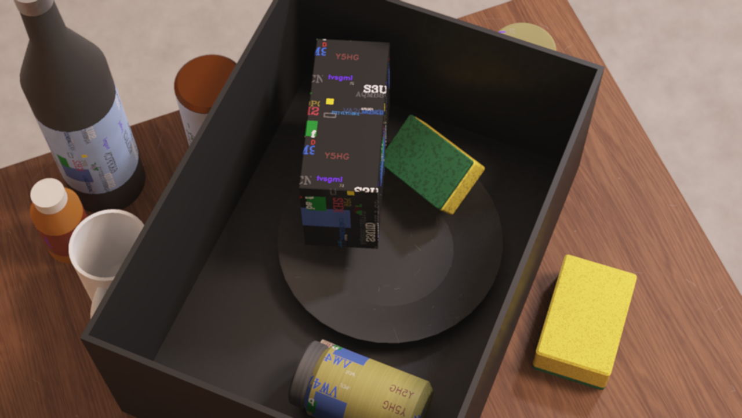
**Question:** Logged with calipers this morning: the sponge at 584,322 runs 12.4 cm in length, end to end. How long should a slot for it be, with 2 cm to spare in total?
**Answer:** 14.4 cm

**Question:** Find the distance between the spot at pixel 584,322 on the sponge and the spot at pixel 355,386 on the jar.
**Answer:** roughly 24.6 cm

